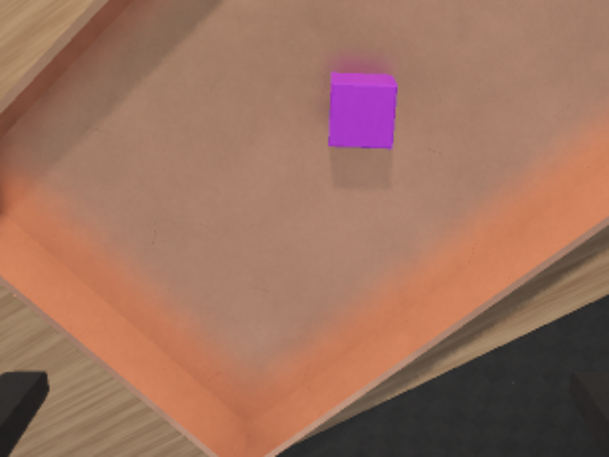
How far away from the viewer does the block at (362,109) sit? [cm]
22.2
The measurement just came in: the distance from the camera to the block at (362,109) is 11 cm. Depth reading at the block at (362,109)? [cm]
11
